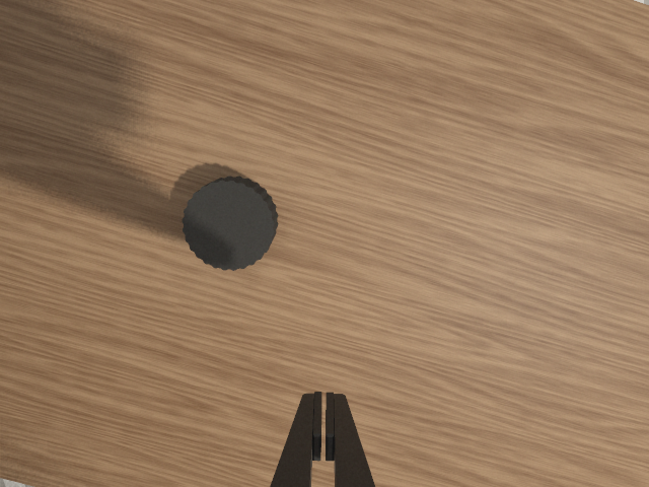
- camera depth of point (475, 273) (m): 0.193
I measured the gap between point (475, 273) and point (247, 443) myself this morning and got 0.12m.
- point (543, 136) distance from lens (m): 0.18
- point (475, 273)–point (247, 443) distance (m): 0.12
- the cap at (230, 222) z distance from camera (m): 0.174
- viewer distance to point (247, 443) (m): 0.212
